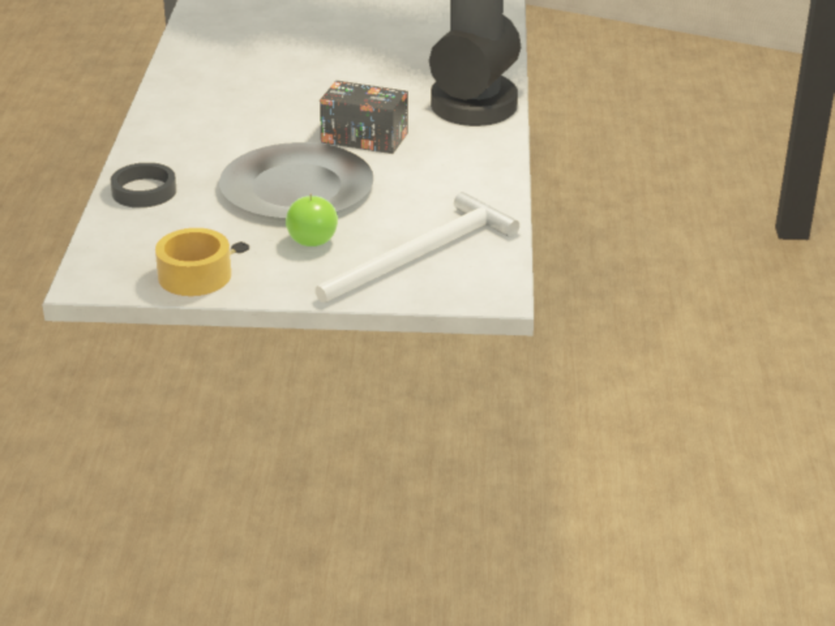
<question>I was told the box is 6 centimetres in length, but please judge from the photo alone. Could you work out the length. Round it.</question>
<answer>About 14 centimetres</answer>
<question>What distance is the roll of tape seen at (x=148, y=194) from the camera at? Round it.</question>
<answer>About 226 centimetres</answer>
